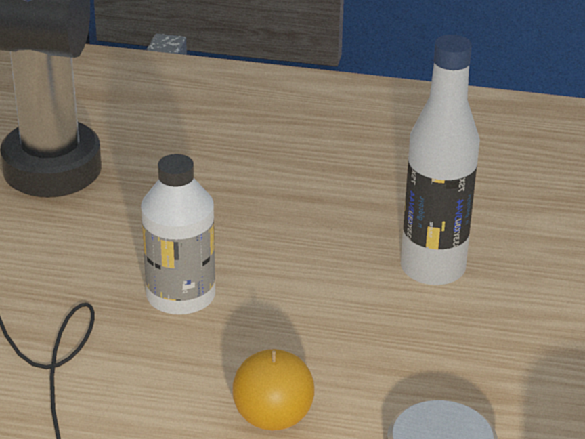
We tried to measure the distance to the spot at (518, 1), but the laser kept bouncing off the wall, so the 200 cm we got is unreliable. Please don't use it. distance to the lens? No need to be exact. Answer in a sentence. The camera is 340 cm from the spot at (518, 1).
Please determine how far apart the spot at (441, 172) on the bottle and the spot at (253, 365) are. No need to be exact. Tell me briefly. Around 24 cm, point to point.
